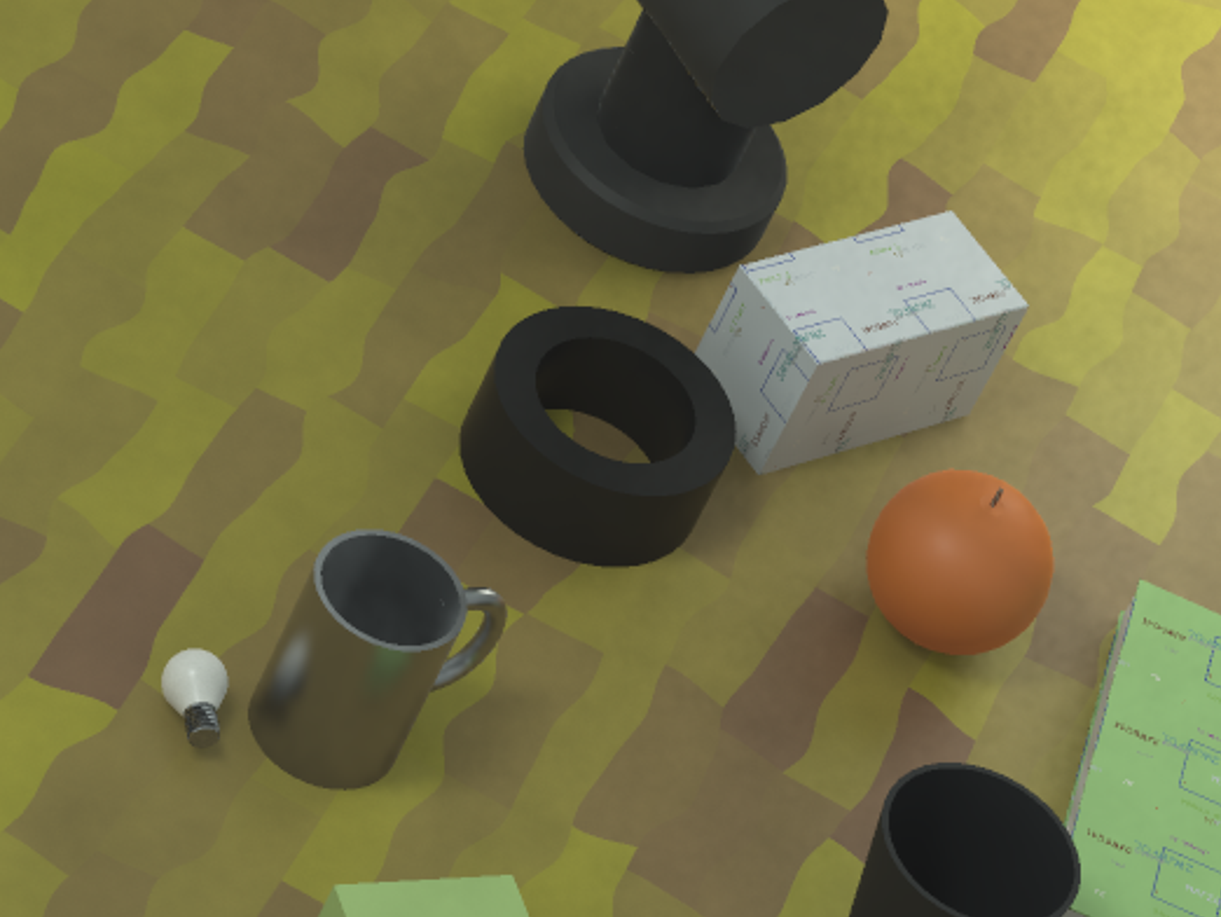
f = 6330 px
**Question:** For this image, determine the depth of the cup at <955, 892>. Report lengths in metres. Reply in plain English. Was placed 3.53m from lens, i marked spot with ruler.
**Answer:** The stated value is 3.53m.

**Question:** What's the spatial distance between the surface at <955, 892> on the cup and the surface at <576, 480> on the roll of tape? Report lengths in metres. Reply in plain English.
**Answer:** I get 0.32m.

